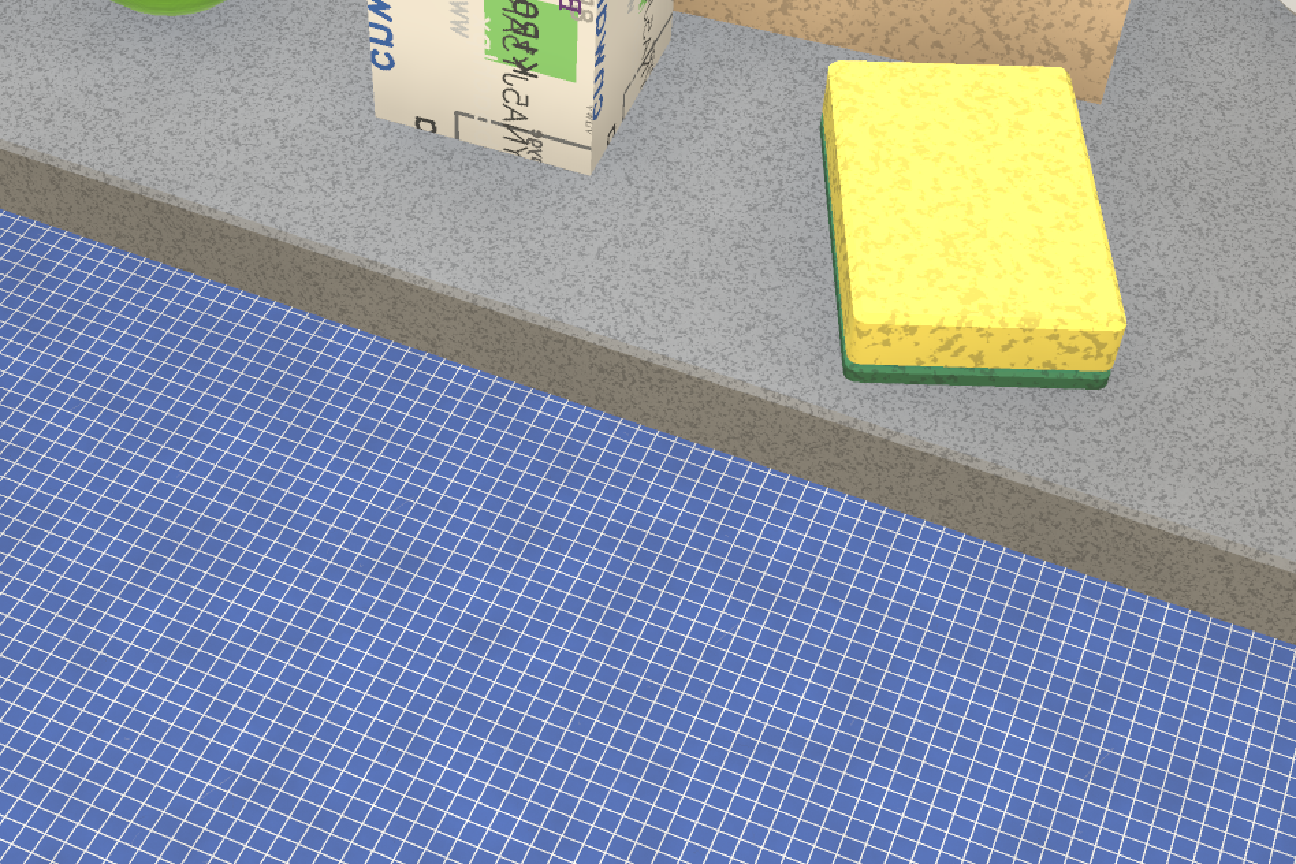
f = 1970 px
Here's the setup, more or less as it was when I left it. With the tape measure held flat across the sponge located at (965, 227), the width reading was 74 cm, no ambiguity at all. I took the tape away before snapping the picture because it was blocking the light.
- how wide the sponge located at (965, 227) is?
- 74 cm can't be right. It looks like about 74 mm.
